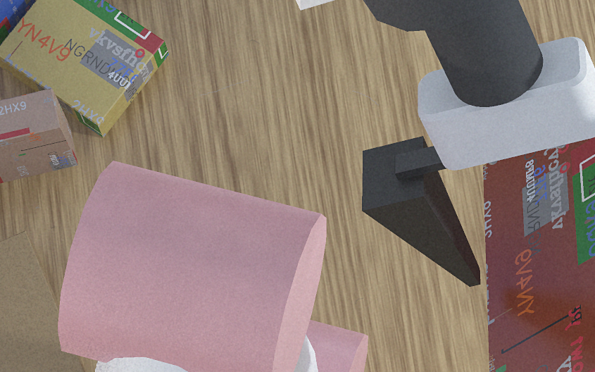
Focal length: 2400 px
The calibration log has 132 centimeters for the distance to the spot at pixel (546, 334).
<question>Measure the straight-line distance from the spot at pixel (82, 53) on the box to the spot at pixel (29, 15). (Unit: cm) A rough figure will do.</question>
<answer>Straight line: 5 centimeters.</answer>
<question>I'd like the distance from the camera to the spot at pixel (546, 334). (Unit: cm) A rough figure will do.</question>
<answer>The camera is 132 centimeters from the spot at pixel (546, 334).</answer>
